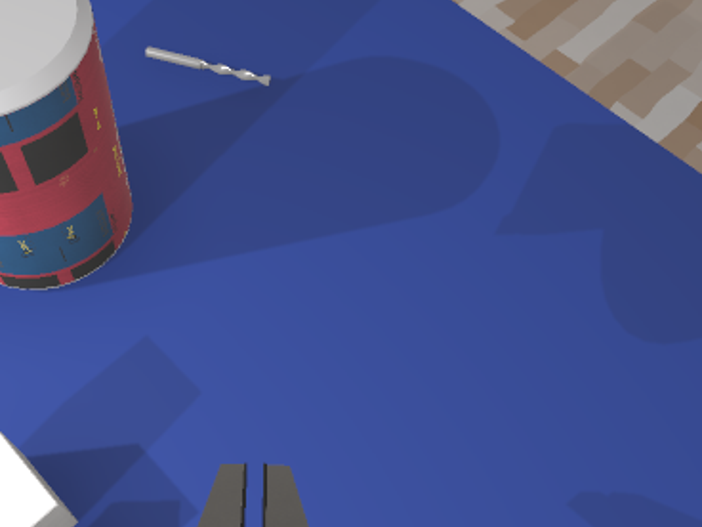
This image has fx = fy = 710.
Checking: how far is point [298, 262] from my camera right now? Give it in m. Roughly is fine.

The camera sees point [298, 262] at a depth of 0.3m.

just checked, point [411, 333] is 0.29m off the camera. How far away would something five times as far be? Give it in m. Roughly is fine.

That comes to 1.45m.

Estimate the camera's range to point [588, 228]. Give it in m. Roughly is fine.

The distance between the lens and point [588, 228] is 0.33m.

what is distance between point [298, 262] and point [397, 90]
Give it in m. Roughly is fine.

As the crow flies, point [298, 262] to point [397, 90] is 0.11m.

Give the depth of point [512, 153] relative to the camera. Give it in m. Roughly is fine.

The range from the camera to point [512, 153] is 0.34m.

